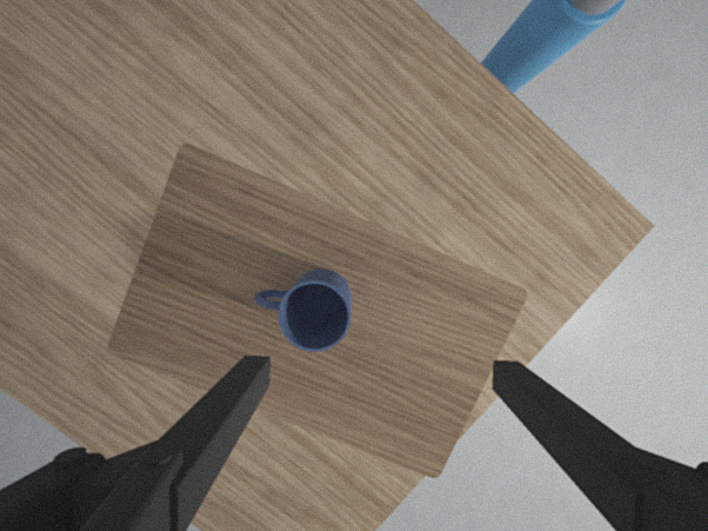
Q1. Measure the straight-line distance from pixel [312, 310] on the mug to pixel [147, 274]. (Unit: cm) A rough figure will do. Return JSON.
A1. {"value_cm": 22}

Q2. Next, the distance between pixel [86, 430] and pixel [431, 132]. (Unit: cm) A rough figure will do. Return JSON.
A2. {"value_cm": 62}

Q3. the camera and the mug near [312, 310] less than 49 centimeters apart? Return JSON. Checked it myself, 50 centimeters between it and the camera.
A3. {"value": false}

